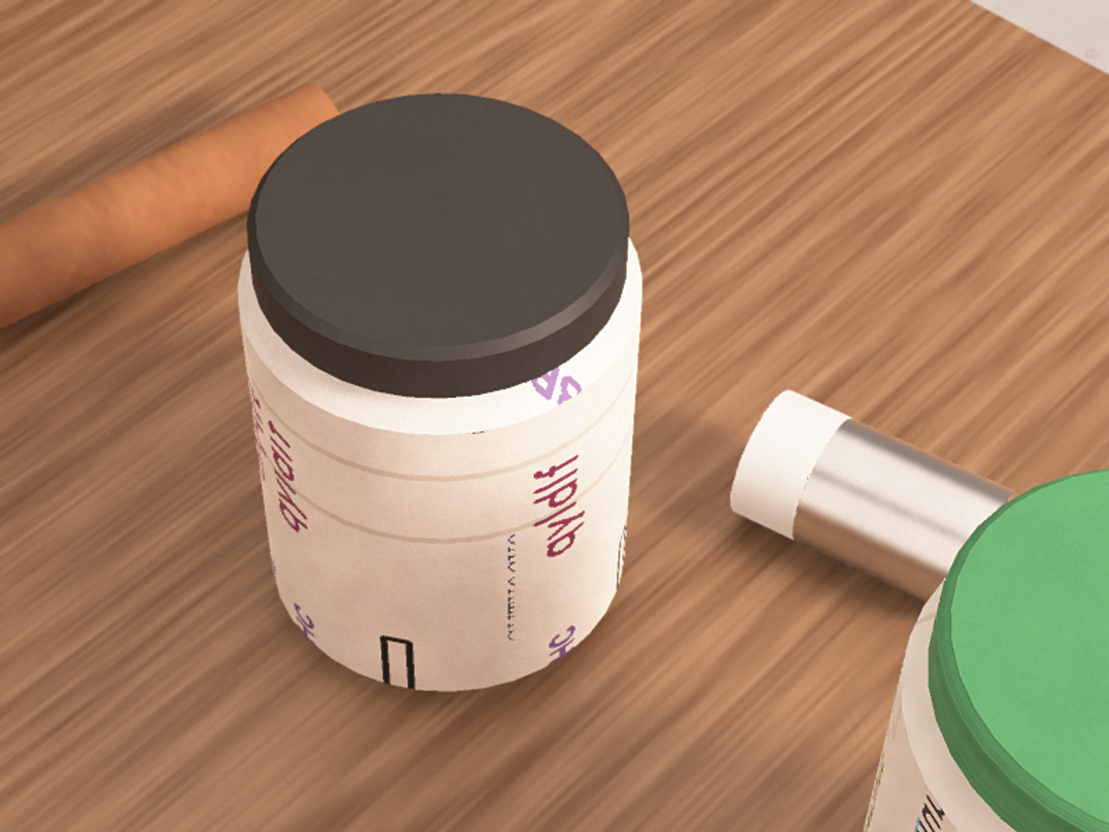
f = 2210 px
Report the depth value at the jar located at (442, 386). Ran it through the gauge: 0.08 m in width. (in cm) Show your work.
Real span = 8.0 cm (from the question)
Endpoints: (250, 392), (634, 392)
Apparent span = 634 - 250 = 384 px
Distance = focal length × real span / apparent span = 2210 × 8.0 / 384 = 46.0 cm
